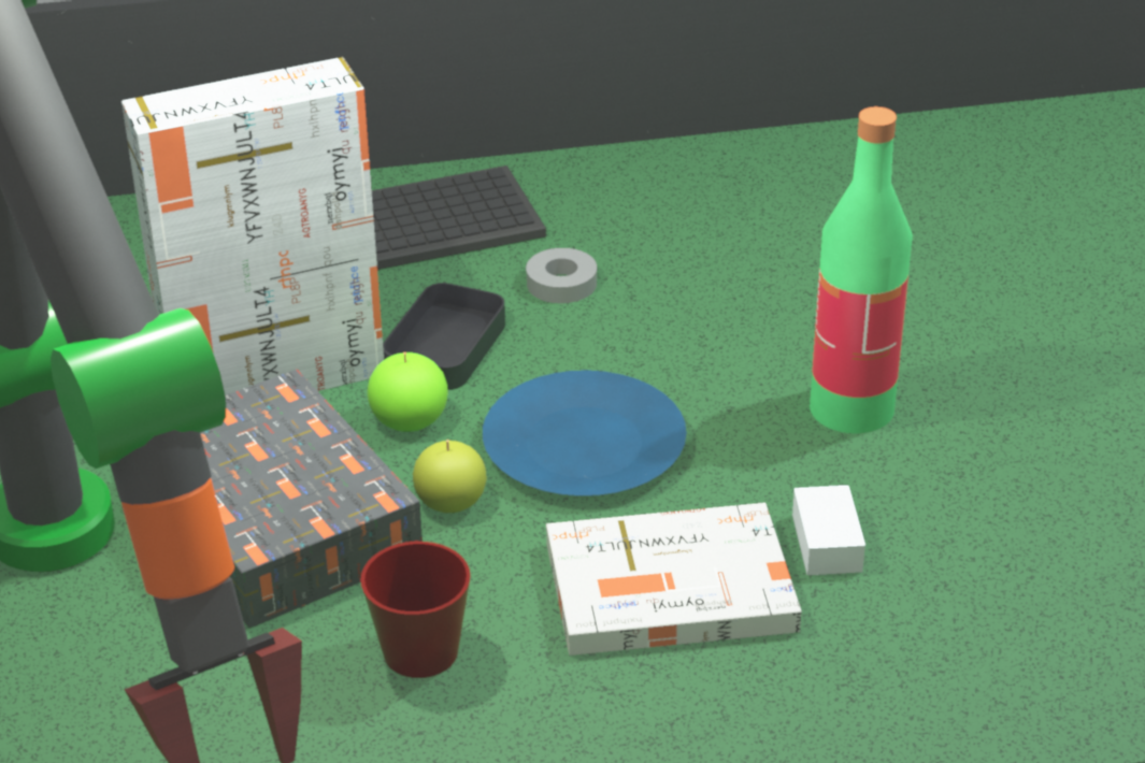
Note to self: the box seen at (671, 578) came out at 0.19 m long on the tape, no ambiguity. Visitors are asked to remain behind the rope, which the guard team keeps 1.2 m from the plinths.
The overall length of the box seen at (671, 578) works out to 0.19 m.
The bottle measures 0.07 m across.
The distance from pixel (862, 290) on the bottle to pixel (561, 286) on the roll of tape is 0.36 m.
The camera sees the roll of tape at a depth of 2.13 m.
